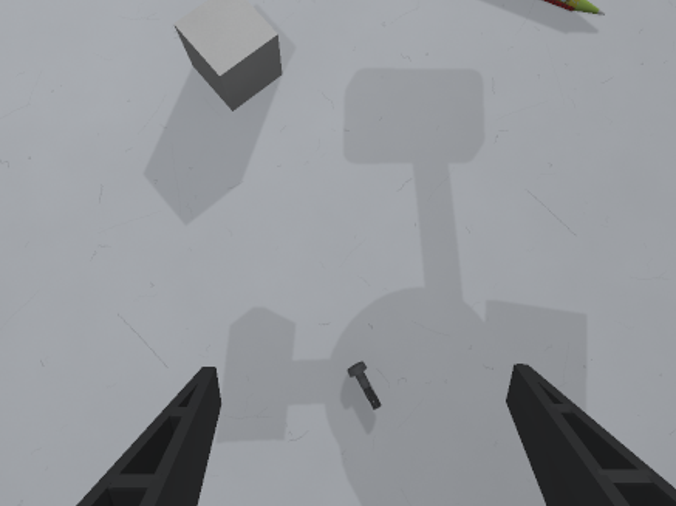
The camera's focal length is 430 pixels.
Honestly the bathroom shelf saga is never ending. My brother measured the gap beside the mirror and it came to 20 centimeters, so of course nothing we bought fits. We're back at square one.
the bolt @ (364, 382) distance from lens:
17.2 centimeters
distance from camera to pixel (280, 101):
19.4 centimeters
